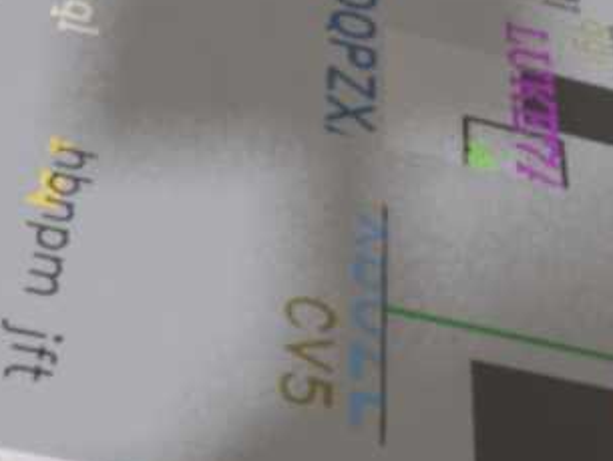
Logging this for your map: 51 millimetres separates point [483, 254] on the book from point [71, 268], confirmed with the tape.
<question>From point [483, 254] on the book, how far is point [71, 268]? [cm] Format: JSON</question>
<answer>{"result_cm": 5.1}</answer>
